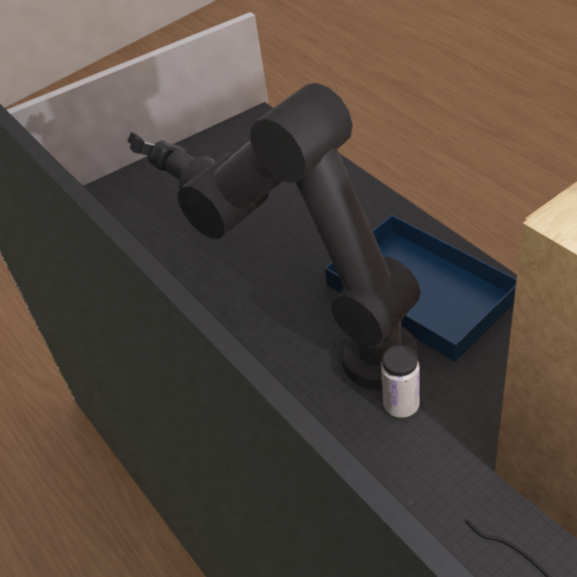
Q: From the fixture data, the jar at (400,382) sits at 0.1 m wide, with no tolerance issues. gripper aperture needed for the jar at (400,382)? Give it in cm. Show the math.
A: Physical size = 10.0 cm (given)
So the width is 10.0 cm.
